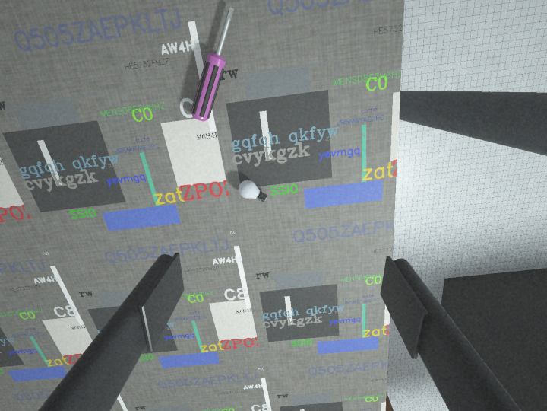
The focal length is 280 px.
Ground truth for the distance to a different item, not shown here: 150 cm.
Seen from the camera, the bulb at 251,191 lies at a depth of 34.4 cm.
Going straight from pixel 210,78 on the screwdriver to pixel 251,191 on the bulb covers 13.3 cm.
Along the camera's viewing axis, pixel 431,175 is 117.2 cm out.
